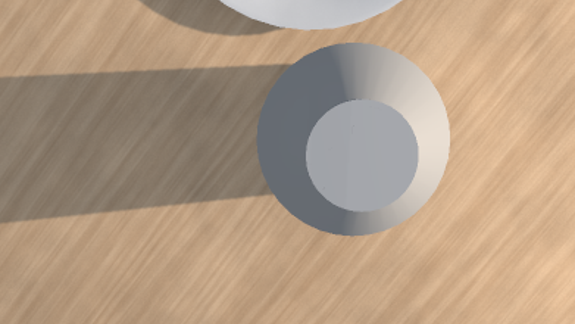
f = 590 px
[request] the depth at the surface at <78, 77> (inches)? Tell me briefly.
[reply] Relative to the camera, the surface at <78, 77> sits at a depth of 12.9 in.
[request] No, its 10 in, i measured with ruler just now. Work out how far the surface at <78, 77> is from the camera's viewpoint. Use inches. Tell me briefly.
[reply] In camera coordinates, the surface at <78, 77> has a depth of 10 in.
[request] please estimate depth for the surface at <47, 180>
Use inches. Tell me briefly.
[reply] The z-distance from the camera to the surface at <47, 180> is 10.2 in.
